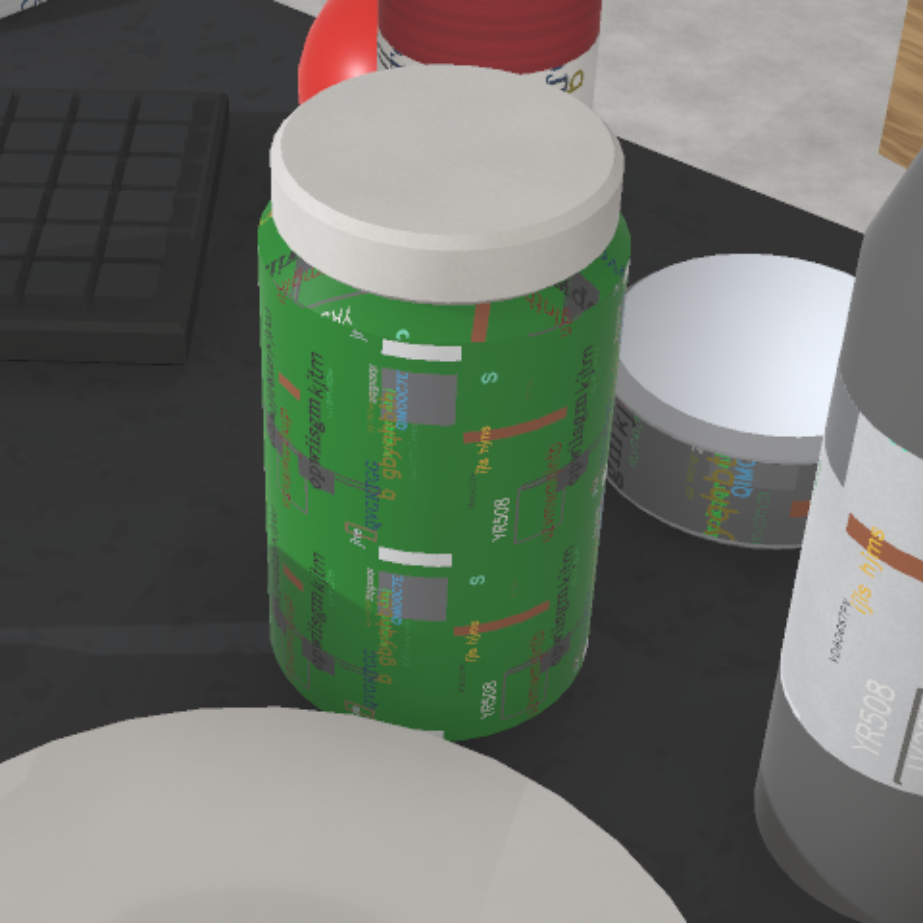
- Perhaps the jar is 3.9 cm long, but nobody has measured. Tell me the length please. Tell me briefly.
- I'd say 14 cm.
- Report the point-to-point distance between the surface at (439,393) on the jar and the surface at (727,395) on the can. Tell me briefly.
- Around 13 cm, point to point.
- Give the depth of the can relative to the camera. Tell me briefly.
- The can sits about 47.6 cm away.
